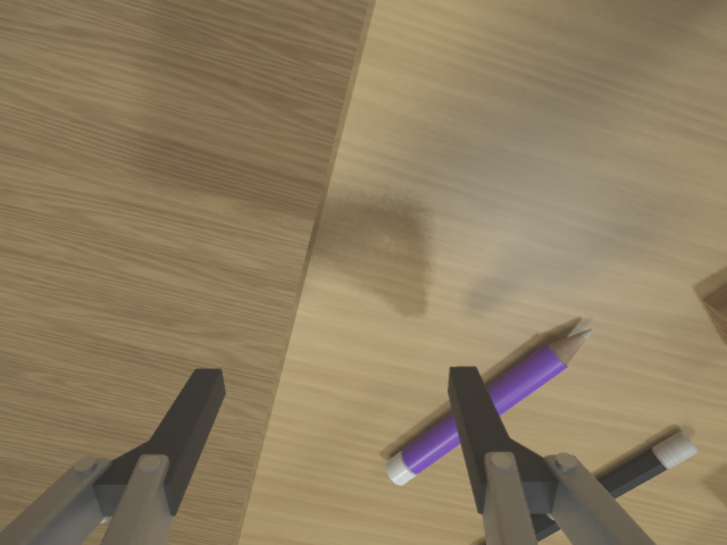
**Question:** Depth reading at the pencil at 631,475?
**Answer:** 20 centimetres.

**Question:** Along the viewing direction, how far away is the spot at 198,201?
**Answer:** 94.2 centimetres.

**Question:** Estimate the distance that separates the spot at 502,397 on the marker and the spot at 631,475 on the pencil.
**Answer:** 7.4 centimetres.

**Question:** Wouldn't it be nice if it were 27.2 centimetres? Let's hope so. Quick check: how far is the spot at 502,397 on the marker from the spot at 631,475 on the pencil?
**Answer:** 7.4 centimetres.

